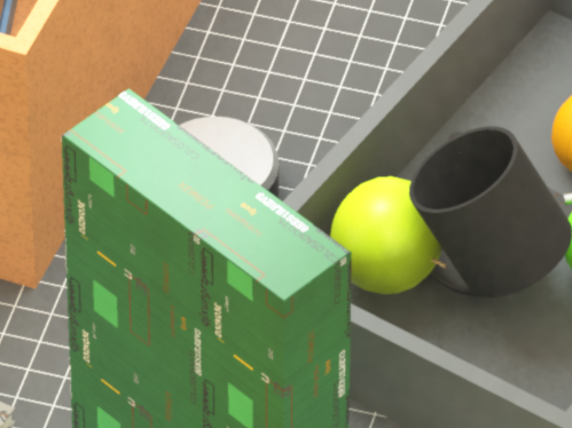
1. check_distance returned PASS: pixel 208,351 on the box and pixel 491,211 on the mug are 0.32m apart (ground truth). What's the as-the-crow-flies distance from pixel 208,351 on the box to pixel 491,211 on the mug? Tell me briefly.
From what you told me, 0.32m.
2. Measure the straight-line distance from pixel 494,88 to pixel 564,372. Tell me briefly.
0.31m
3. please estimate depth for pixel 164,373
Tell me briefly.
That's 4.42m.
